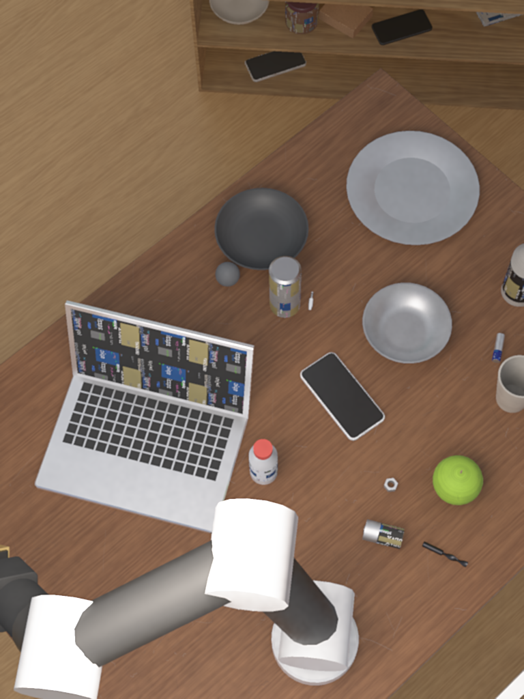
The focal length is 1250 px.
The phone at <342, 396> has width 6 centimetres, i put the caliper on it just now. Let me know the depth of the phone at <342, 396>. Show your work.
True size ≈ 6.0 cm (from the question)
Edge pixels: (325, 409), (358, 383)
Size in pixels = √((358 - 325)² + (409 - 383)²) = 42 px
Depth = focal length · true size / size in pixels = 1250 · 6.0 / 42 = 178.6 cm
